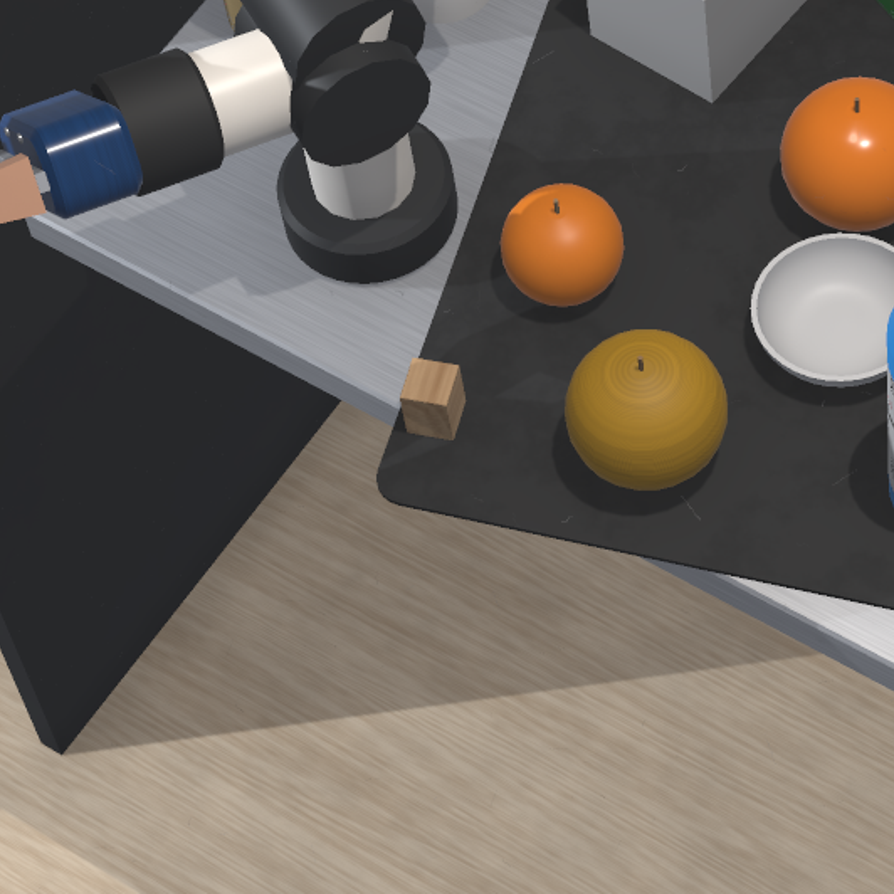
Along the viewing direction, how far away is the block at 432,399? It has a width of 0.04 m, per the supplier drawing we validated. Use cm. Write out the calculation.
Actual size ≈ 4.0 cm (as stated)
Edges: (402, 393), (464, 404)
Size in the image = sqrt((464 - 402)^2 + (404 - 393)^2) = 63 px
Focal length ≈ 3620 px
Distance from the camera = focal length * actual size / size in the image = 3620 * 4.0 / 63 = 229.8 cm
